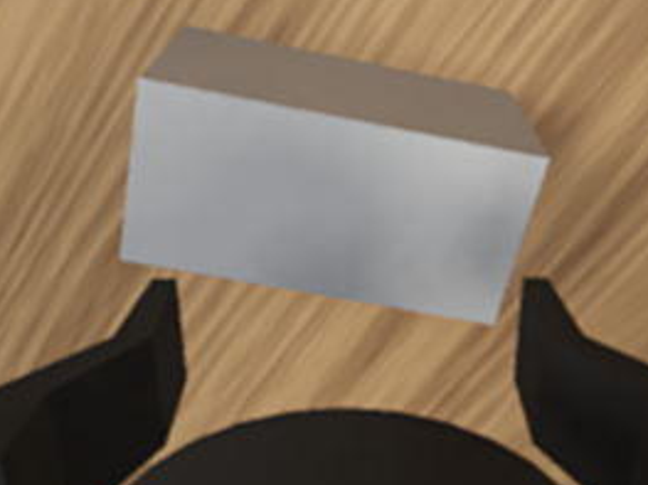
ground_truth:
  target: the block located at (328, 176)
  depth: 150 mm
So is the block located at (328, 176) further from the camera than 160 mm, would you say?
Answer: No.
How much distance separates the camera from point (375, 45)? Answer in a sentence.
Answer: The distance from the camera to point (375, 45) is 179 mm.
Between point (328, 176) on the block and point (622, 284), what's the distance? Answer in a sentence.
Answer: The distance from point (328, 176) on the block to point (622, 284) is 103 mm.
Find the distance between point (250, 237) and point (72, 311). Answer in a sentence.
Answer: Measured in 3D, the distance from point (250, 237) to point (72, 311) is 85 mm.
